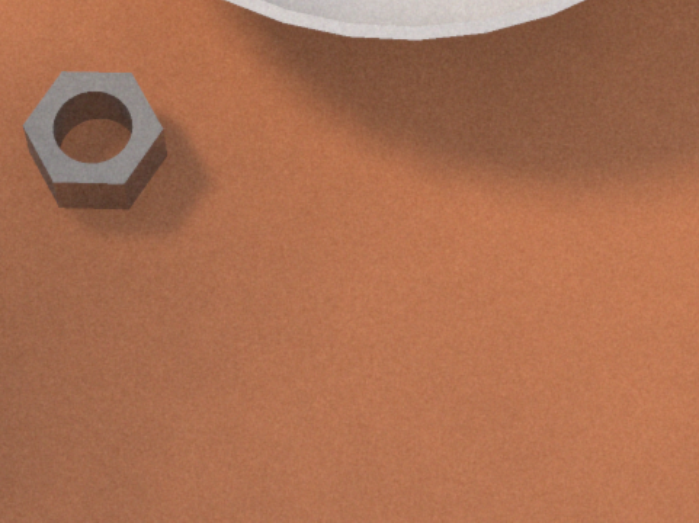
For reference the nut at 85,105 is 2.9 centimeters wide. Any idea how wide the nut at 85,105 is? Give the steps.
Actual size ~ 2.9 cm (your figure)
So the width is 2.9 cm.
